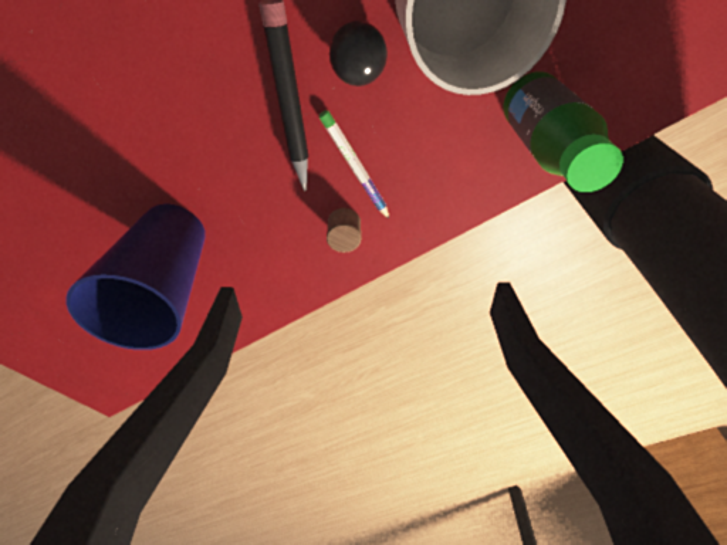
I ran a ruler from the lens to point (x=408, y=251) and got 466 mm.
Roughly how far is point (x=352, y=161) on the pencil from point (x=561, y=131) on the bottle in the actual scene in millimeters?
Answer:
177 mm
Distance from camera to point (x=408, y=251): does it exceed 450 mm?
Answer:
yes
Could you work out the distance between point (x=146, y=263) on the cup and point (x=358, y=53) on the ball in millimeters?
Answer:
231 mm
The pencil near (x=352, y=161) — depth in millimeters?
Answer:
385 mm
